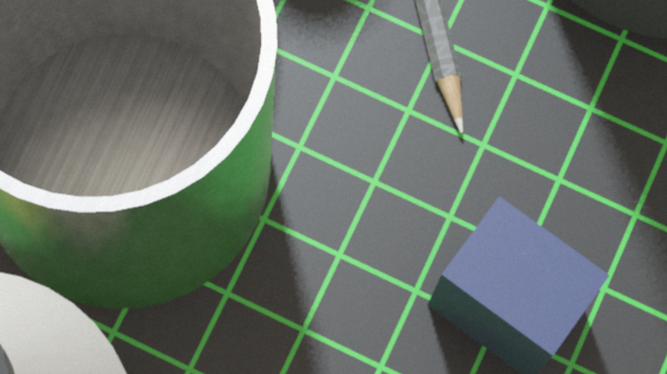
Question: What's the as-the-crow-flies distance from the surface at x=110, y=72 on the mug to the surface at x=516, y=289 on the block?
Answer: roughly 12 centimeters

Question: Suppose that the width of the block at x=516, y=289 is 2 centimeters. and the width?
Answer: 2 centimeters

